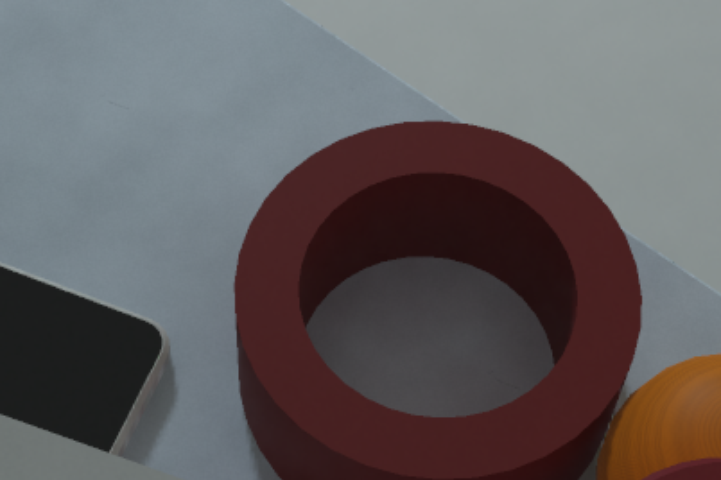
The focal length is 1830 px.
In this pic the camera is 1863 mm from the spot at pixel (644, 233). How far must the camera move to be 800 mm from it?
1063 mm

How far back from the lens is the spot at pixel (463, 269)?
~690 mm

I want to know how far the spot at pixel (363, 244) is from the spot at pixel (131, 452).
~113 mm

